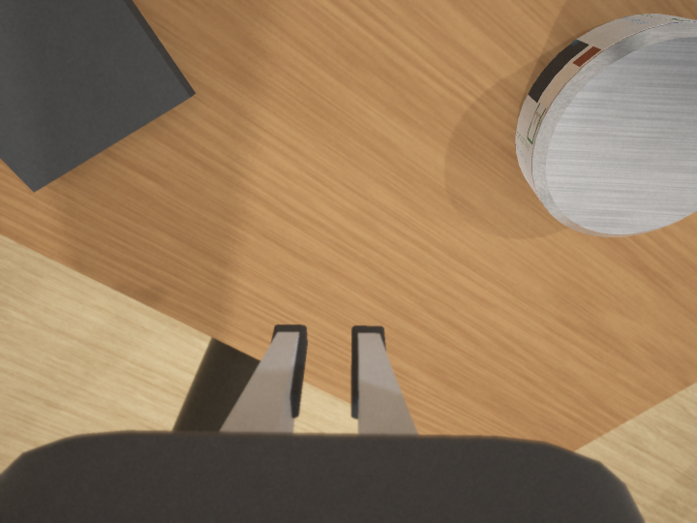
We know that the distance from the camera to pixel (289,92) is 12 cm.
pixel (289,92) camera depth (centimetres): 12
